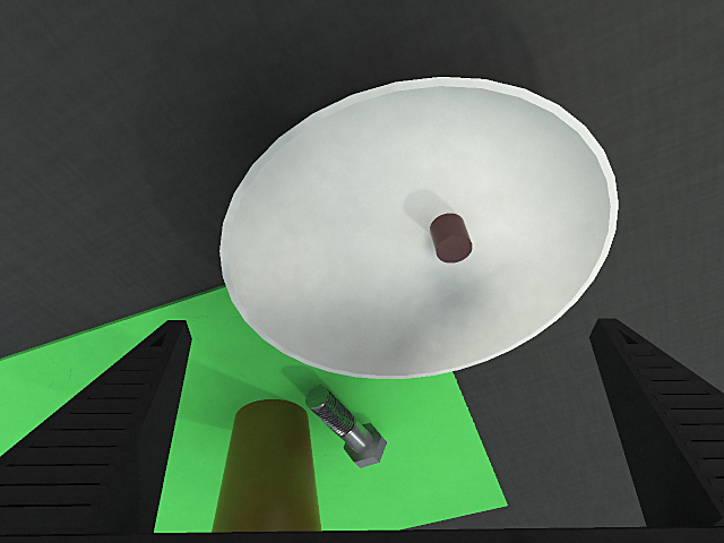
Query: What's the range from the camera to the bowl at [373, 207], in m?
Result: 0.23 m.
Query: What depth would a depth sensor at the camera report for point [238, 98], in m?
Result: 0.197 m.
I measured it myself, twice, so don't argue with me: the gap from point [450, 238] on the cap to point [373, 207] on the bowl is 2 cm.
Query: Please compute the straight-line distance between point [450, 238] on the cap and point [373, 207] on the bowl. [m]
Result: 0.02 m.
